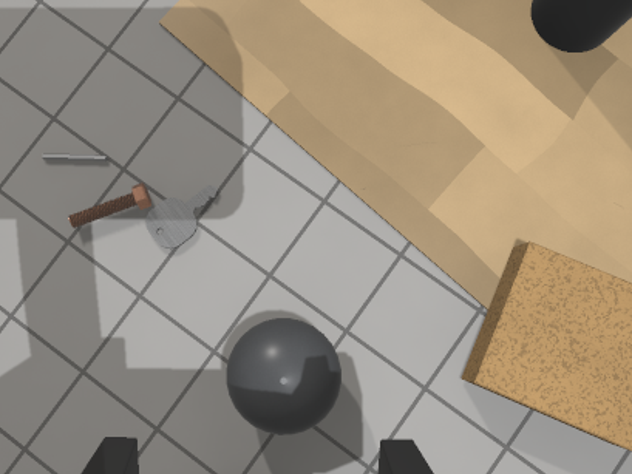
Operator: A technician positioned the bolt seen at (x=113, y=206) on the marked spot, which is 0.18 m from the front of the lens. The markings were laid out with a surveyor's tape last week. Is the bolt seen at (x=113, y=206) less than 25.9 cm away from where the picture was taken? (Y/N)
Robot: Y
